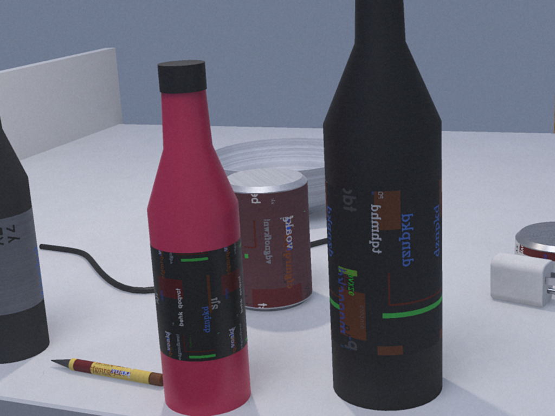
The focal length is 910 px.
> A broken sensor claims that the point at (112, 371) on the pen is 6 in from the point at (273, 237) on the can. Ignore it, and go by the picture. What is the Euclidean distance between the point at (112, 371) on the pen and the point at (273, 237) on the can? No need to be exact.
7 in
